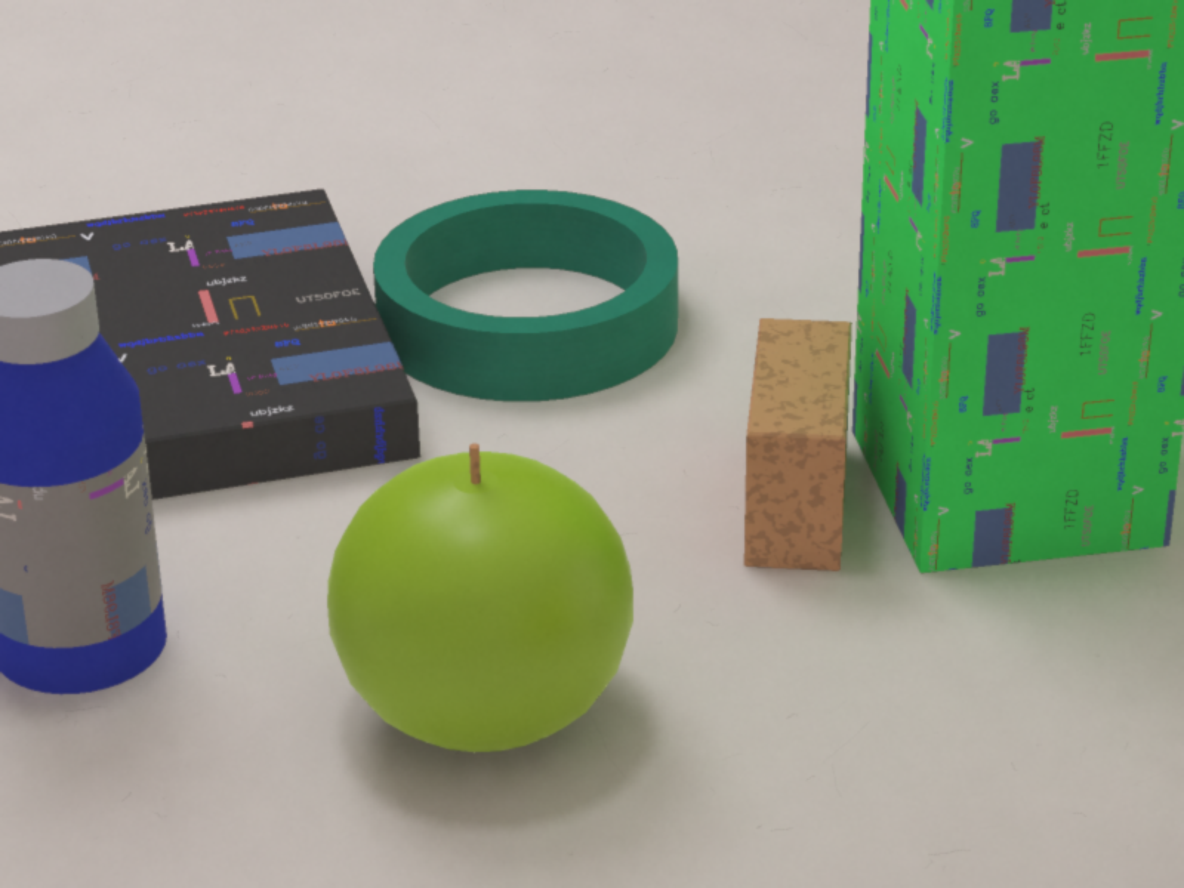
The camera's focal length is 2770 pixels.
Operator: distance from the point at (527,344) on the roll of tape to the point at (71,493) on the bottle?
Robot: ~18.5 centimetres
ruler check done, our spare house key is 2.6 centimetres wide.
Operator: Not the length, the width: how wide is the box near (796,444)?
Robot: ~2.6 centimetres
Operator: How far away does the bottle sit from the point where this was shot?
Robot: ~68.8 centimetres
